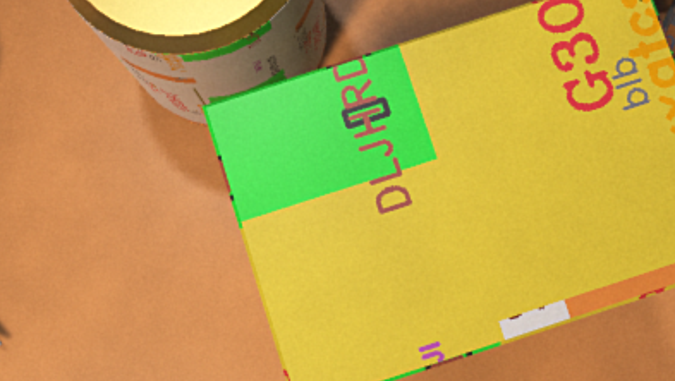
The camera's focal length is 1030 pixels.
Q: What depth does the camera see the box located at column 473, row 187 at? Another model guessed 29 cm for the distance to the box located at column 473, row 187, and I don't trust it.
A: That's 21.6 cm.
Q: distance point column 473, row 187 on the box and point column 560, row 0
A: Looks like 4.5 cm.
